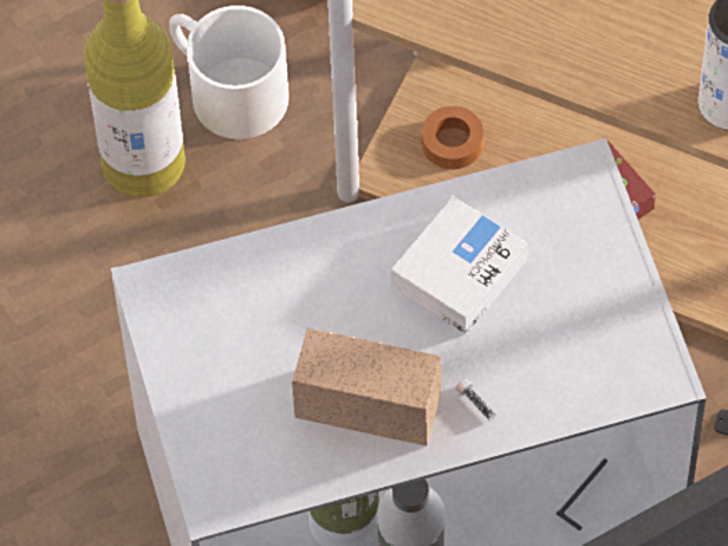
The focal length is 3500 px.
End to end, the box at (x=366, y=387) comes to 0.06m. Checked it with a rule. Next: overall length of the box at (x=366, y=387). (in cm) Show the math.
Actual size ≈ 6.0 cm (from the question)
No estimate is needed, so the answer is 6.0 cm.
